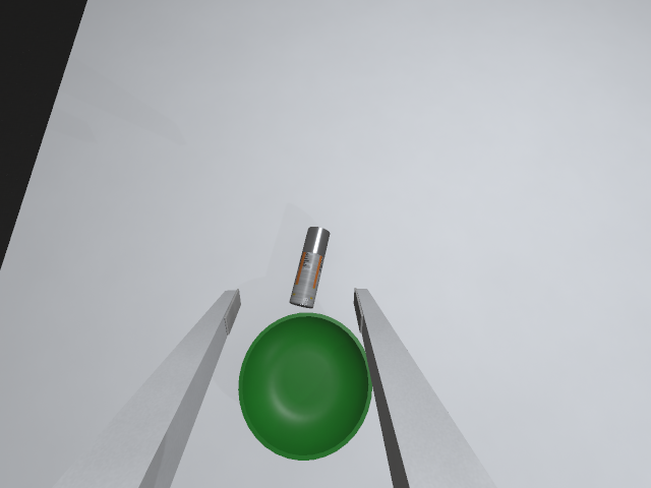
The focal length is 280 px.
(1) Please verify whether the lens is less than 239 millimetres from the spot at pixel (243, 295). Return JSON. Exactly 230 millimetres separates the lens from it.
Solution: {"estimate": true}
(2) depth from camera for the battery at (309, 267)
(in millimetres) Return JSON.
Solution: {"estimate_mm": 218}
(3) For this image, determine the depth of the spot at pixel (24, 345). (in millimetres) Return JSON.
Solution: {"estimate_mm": 216}
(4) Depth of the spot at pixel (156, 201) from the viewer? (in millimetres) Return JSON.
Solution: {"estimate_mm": 257}
